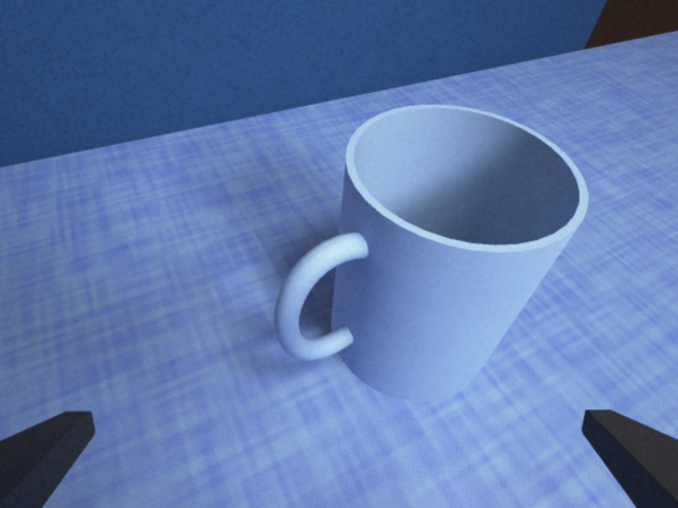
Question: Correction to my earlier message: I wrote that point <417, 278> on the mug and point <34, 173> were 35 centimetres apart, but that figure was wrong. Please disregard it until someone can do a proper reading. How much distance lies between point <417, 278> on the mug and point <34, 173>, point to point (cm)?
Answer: 31.2 centimeters

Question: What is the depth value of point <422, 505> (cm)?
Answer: 18.1 centimeters

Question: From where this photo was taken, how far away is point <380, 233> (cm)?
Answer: 14.1 centimeters

